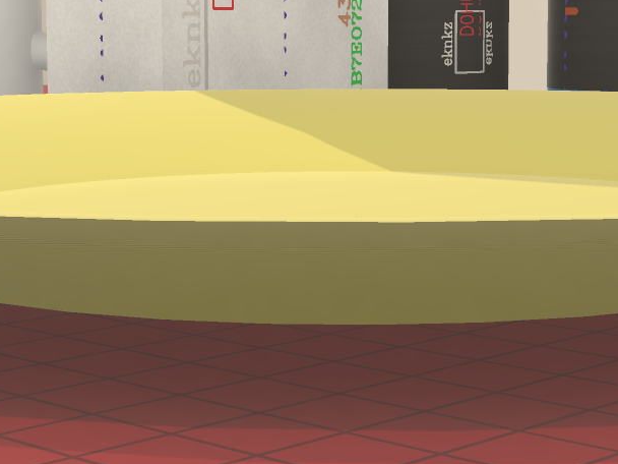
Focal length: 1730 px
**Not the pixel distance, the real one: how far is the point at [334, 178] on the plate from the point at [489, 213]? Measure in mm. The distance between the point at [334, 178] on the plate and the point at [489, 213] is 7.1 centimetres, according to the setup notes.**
71 millimetres

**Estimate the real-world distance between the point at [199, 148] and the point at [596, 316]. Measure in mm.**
about 182 millimetres

